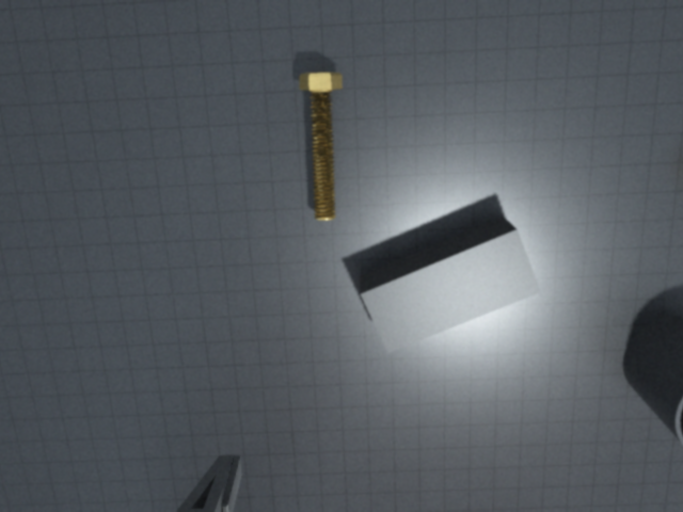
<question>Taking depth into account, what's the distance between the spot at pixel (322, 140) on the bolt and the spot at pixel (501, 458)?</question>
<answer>302 mm</answer>
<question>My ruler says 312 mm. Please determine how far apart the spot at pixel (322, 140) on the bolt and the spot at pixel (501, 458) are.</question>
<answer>312 mm</answer>
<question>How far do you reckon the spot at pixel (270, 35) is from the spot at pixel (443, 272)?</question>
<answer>206 mm</answer>
